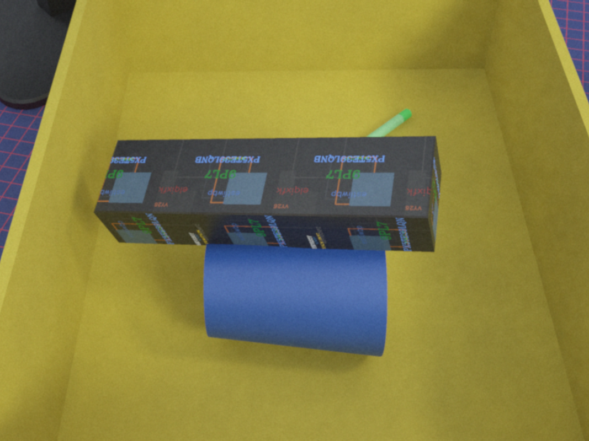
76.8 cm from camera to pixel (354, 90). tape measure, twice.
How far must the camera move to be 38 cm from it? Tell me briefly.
Going by the figure you gave, it's 38.8 cm.
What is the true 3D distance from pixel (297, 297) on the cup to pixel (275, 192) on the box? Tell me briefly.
From pixel (297, 297) on the cup to pixel (275, 192) on the box it is 6.9 cm.
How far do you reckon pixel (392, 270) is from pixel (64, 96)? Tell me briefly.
In the real scene, pixel (392, 270) and pixel (64, 96) are separated by 27.3 cm, point to point.
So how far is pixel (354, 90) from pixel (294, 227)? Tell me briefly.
Between pixel (354, 90) and pixel (294, 227), the distance is 29.8 cm.
